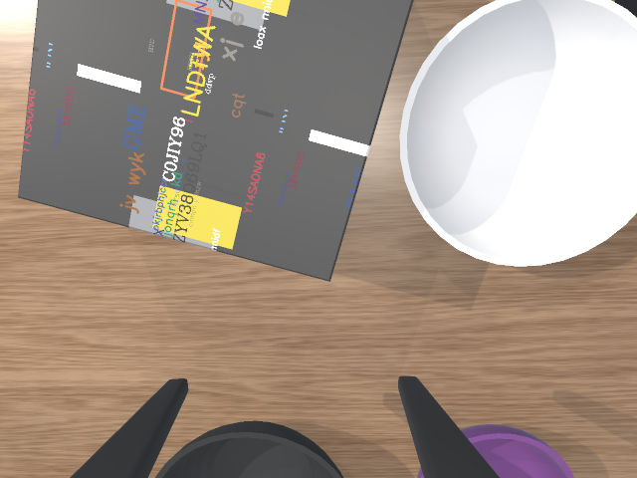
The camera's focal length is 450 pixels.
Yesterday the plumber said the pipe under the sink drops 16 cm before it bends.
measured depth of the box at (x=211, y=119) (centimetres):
15
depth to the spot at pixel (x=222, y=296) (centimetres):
23
